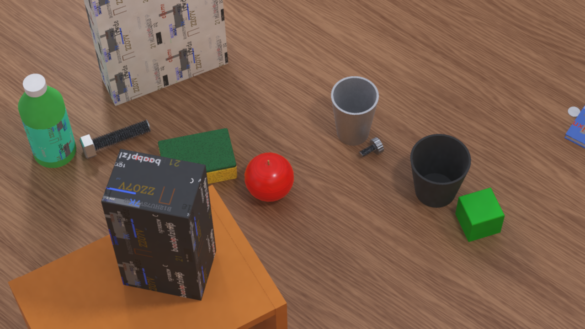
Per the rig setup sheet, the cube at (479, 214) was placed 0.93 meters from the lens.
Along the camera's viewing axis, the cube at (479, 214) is 0.93 meters out.
